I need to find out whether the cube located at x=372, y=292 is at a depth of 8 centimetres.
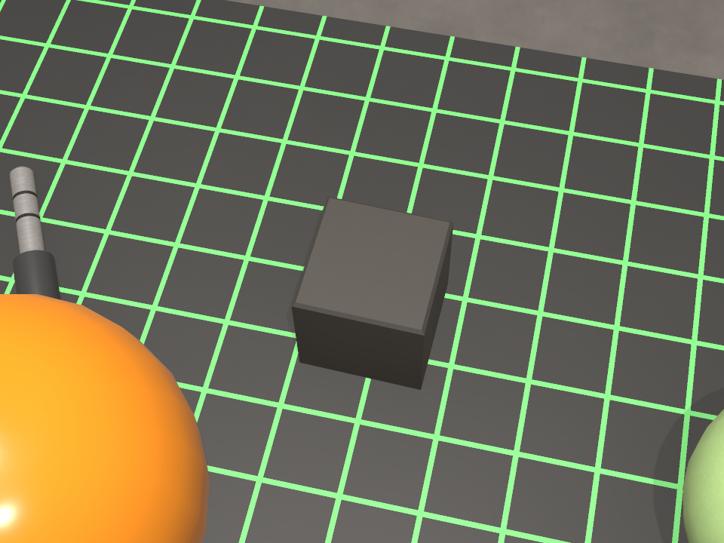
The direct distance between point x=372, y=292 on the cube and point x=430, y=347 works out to 3 centimetres.
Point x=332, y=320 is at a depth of 27 centimetres.
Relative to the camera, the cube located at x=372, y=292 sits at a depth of 27 centimetres.
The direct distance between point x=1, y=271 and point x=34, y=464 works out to 12 centimetres.
